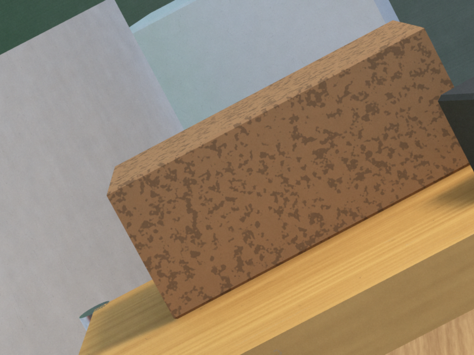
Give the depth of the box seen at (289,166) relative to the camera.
446 mm

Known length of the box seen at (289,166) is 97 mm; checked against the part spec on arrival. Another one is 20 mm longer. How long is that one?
117 mm

